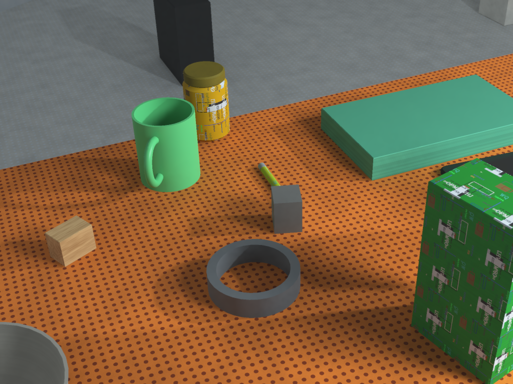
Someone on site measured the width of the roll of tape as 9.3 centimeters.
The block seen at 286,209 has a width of 3.4 centimeters.
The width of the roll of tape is 9.3 centimeters.
